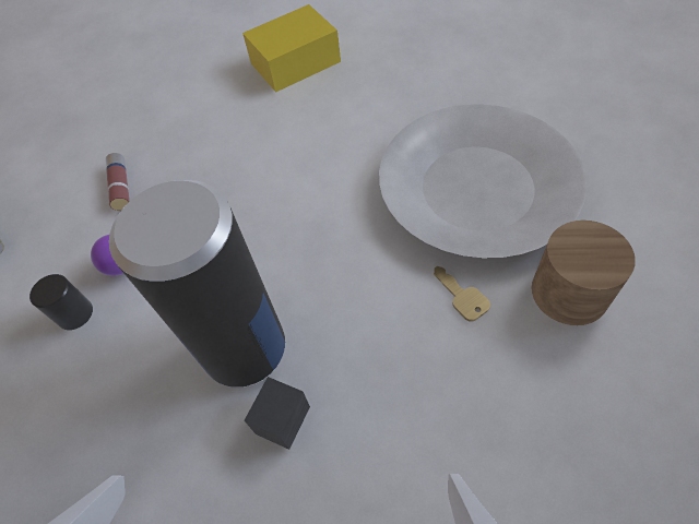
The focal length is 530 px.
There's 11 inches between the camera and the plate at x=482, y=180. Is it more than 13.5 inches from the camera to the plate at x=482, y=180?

Nope.

